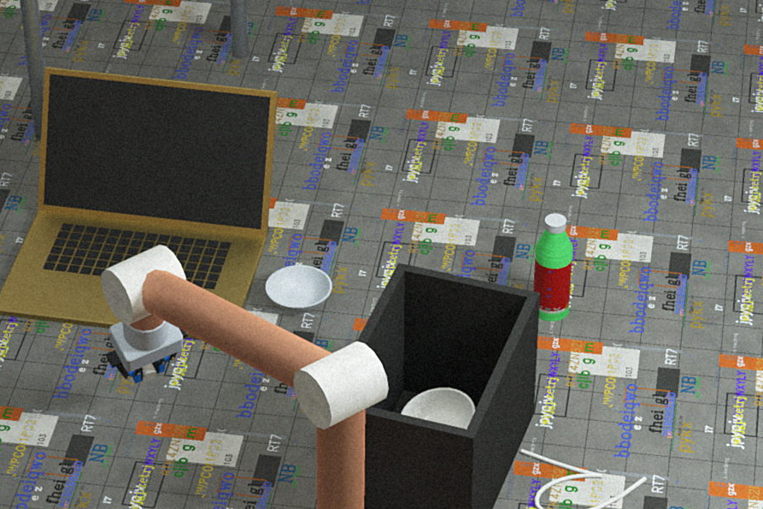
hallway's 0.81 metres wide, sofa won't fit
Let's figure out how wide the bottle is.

roughly 0.05 metres

